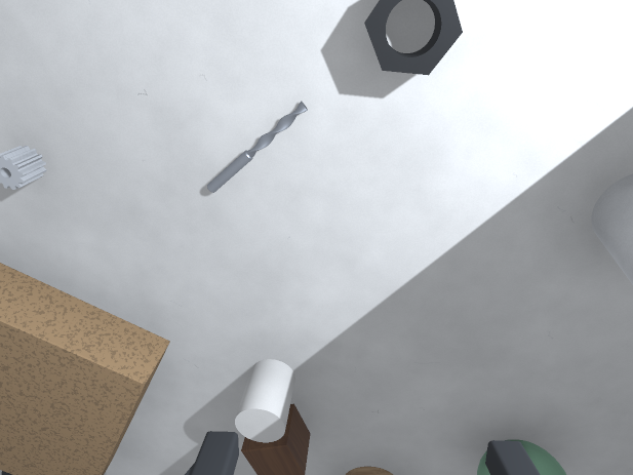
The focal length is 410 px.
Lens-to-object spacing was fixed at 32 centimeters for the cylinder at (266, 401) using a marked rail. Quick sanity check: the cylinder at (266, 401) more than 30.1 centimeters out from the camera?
yes
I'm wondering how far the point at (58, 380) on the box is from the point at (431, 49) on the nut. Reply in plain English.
I get 36 centimeters.
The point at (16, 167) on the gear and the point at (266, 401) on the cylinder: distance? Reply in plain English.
It comes to 24.1 centimeters.
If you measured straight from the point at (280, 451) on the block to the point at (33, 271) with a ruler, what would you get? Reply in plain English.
It comes to 25.8 centimeters.
